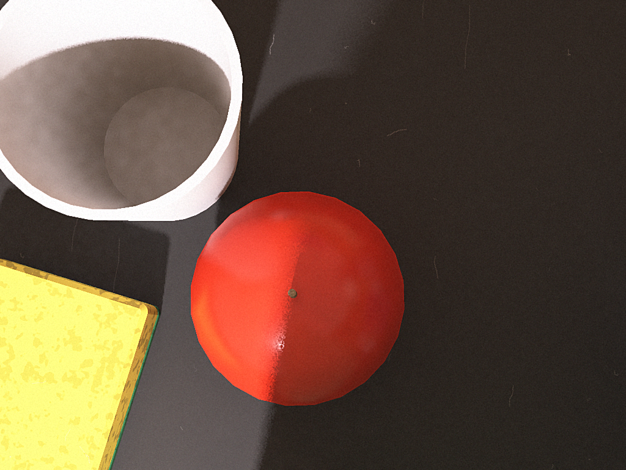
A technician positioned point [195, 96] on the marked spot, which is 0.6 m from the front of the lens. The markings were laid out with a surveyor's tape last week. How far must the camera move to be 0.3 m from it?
That would be 0.3 m.

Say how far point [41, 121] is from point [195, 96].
0.109 m

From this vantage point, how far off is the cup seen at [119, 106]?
0.598 m from the camera.

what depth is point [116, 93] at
0.583 m from the camera.

